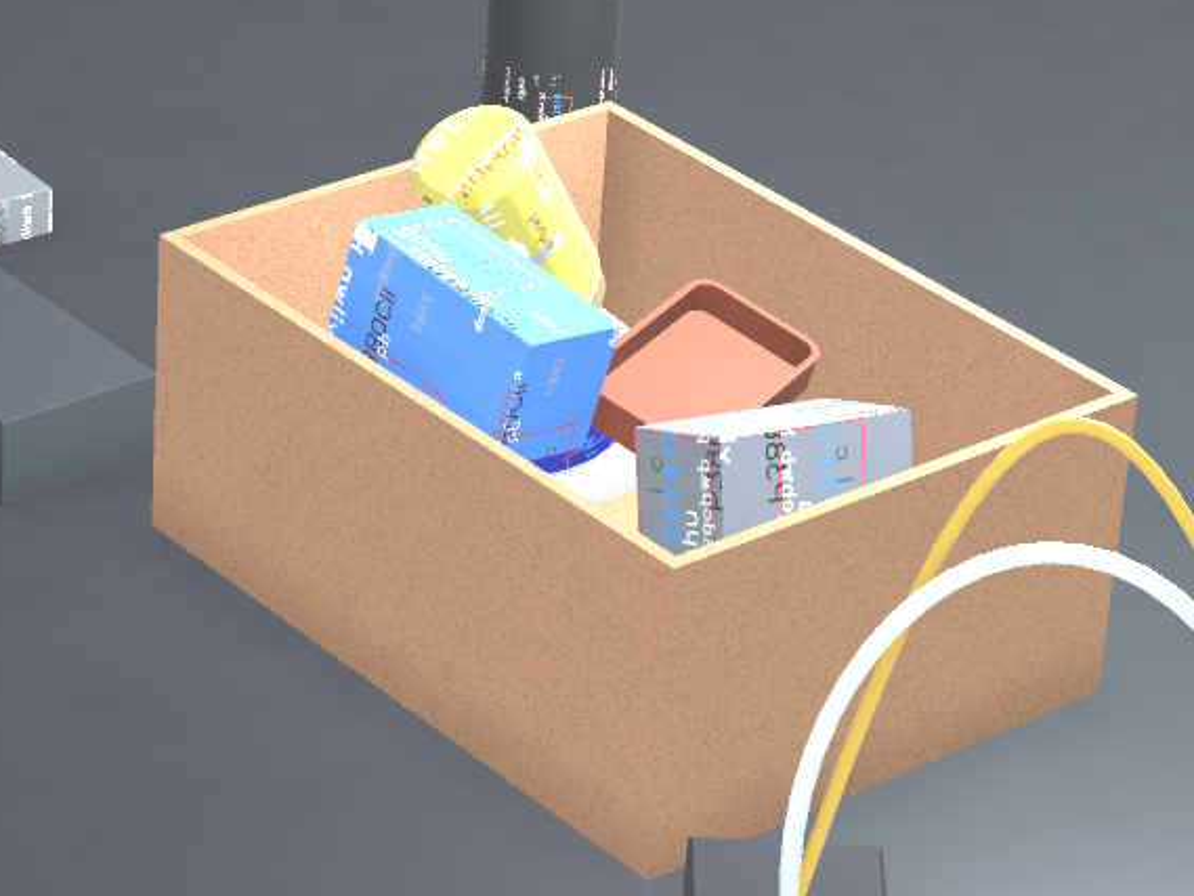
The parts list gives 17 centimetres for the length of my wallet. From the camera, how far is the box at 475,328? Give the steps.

Physical size ≈ 14.5 cm
Edges: (353, 244), (597, 402)
Size in the image = √((597 - 353)² + (402 - 244)²) = 291 px
Focal length ≈ 4850 px
Depth = focal length · physical size / size in the image = 4850 · 14.5 / 291 = 241.7 cm
